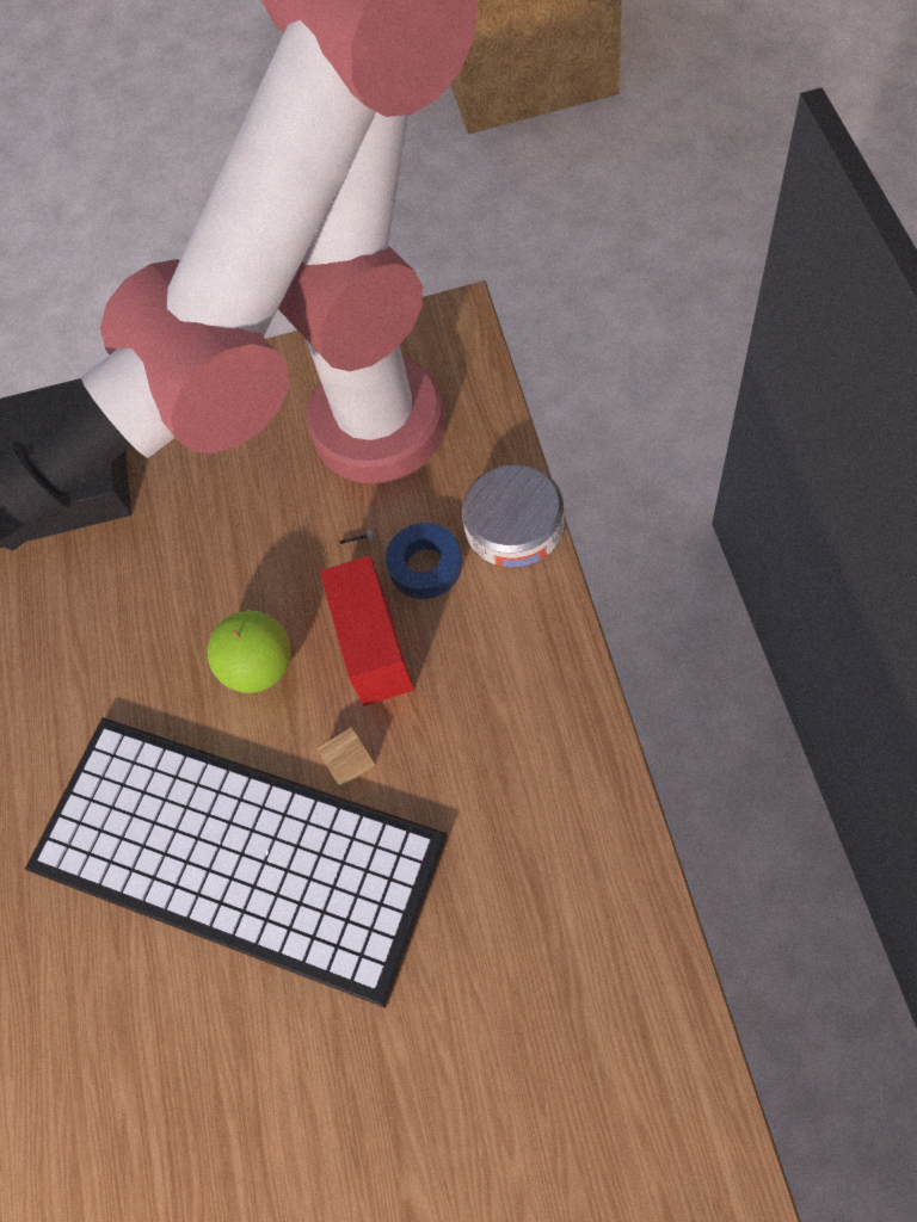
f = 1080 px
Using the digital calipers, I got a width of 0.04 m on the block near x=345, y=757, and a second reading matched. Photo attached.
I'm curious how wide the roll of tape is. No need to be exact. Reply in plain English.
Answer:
0.08 m
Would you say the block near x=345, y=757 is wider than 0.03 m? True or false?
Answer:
true
